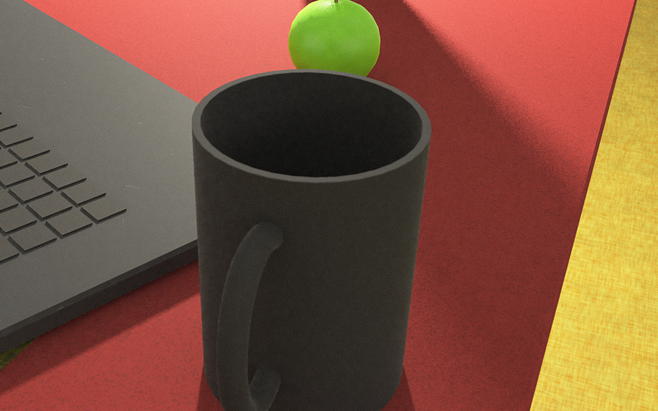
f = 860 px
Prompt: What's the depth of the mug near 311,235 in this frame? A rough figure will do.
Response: 28 cm

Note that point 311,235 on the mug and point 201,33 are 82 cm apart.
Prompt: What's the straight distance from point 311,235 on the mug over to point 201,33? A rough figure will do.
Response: 82 cm

